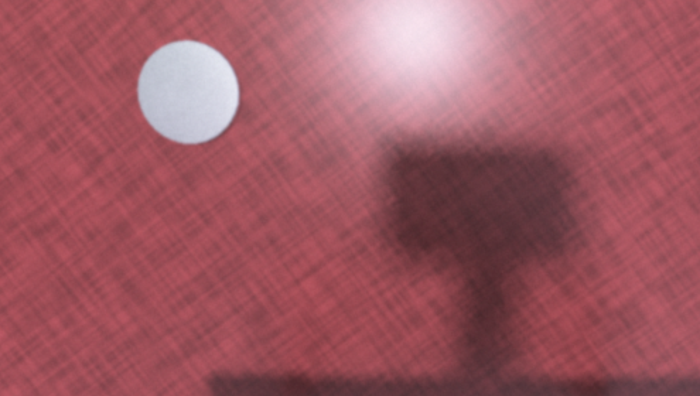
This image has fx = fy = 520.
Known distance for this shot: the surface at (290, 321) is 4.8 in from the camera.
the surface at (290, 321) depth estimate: 4.8 in
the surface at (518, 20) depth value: 4 in
